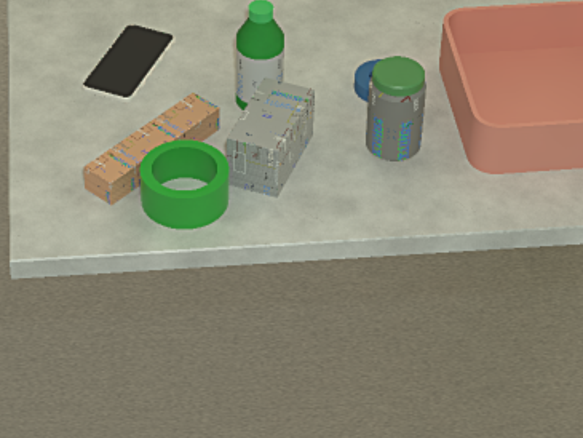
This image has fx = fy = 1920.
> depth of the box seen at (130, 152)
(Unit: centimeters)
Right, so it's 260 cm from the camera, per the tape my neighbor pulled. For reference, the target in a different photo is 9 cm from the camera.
260
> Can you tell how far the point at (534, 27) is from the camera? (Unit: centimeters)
283
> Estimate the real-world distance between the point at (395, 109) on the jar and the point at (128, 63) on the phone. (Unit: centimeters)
44
